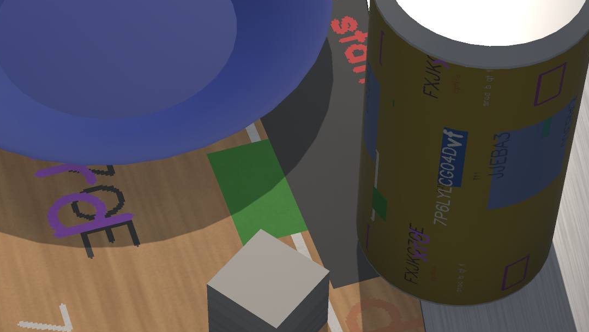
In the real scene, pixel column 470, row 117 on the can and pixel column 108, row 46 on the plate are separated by 192 millimeters, point to point.
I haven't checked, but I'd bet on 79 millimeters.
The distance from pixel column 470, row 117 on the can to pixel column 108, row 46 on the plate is 192 millimeters.
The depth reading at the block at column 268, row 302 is 541 millimeters.
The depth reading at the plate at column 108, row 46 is 643 millimeters.
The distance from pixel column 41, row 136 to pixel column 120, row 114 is 34 millimeters.
